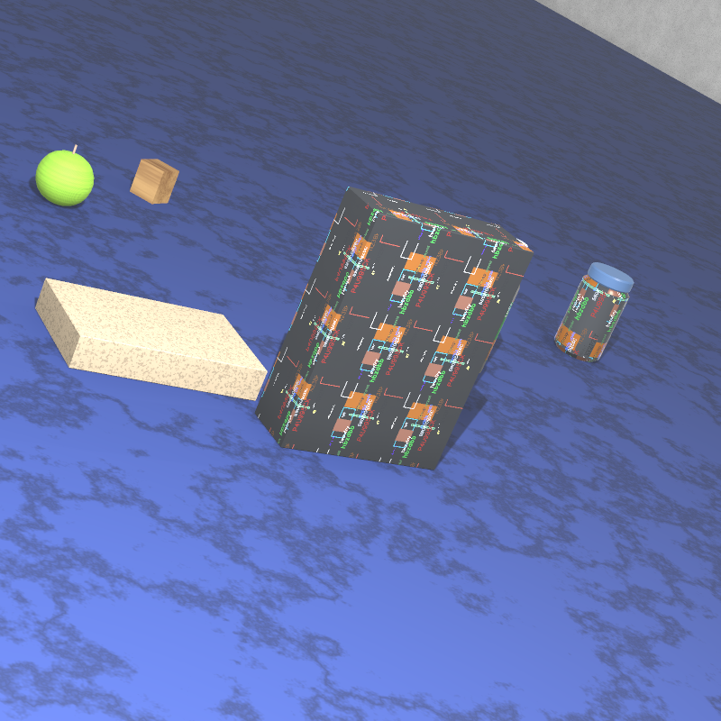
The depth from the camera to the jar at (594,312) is 1.89 m.
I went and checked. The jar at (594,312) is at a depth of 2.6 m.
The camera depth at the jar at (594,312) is 2.6 m.
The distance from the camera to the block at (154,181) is 2.5 m.
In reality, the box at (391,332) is 0.24 m wide.
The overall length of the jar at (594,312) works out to 0.16 m.
